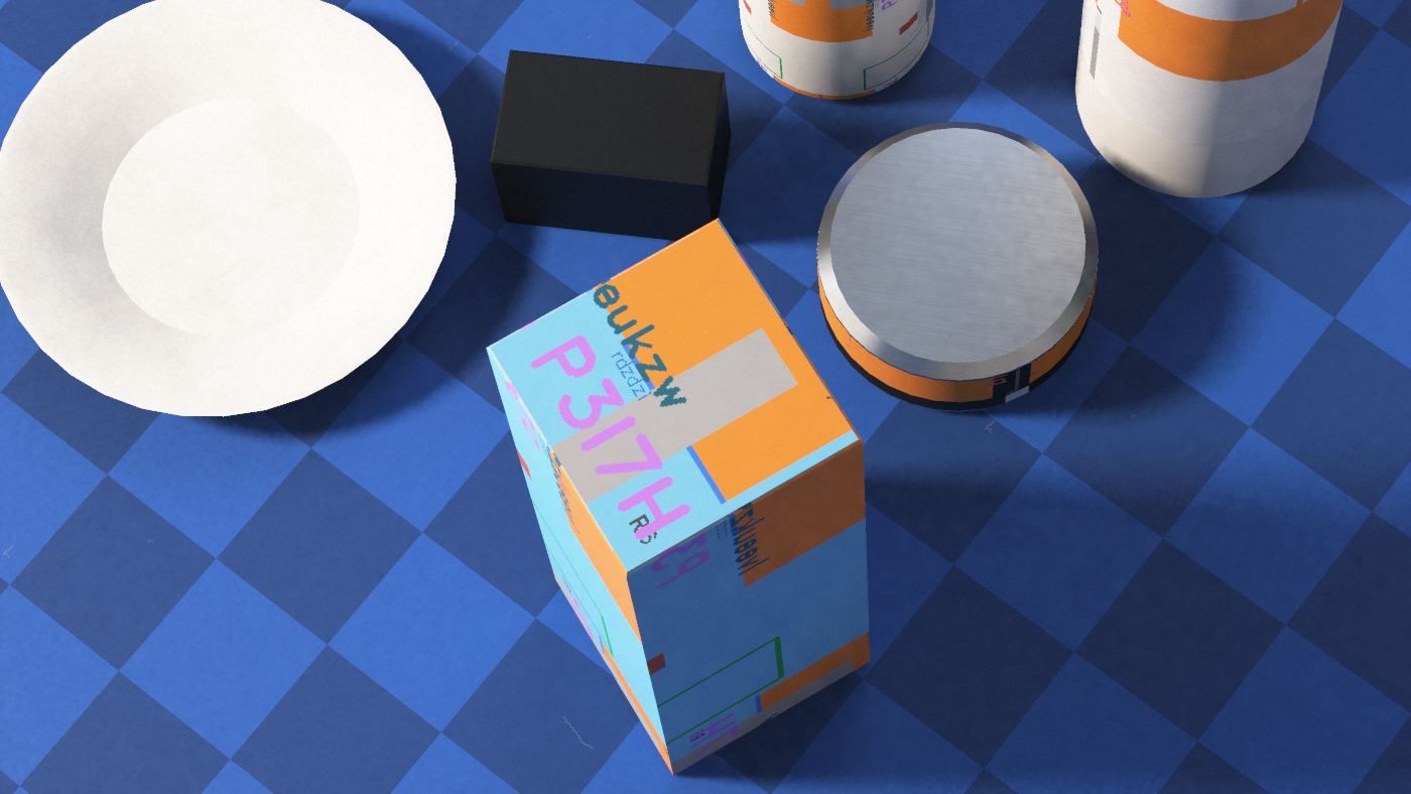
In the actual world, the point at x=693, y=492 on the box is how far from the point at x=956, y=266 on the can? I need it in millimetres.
215
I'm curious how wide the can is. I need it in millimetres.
84
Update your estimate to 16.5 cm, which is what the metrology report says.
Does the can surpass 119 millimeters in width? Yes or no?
yes
